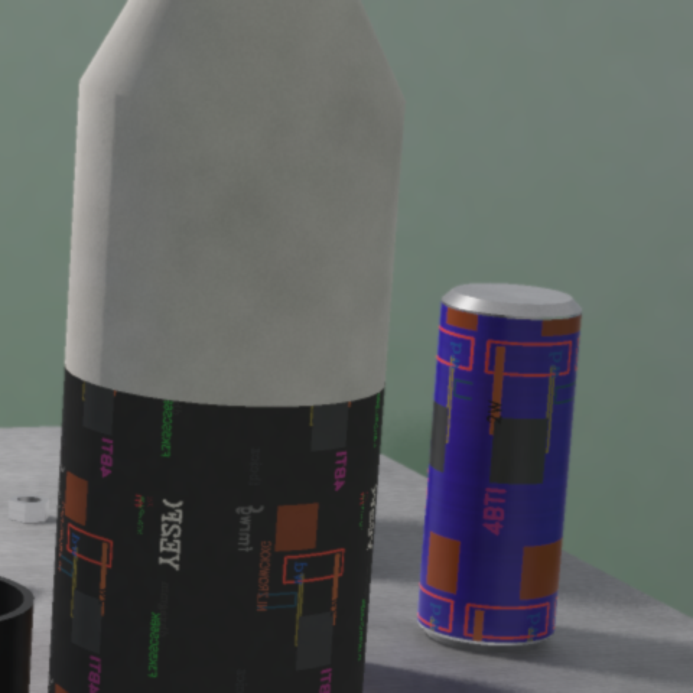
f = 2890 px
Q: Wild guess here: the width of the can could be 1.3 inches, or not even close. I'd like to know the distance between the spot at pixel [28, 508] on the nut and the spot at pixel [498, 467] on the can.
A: It comes to 9.9 inches.
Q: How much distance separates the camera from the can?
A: I'd estimate 42.3 inches.
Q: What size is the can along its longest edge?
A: Looks like 5.5 inches.
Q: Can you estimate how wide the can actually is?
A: Around 2.1 inches across.
